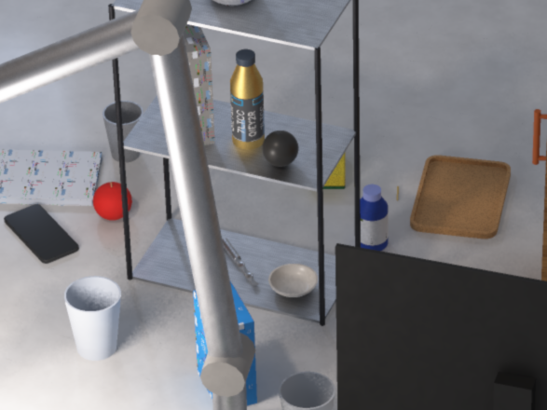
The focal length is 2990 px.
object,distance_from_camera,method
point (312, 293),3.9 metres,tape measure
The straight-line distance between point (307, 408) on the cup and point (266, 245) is 0.41 metres.
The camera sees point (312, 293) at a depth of 3.9 metres.
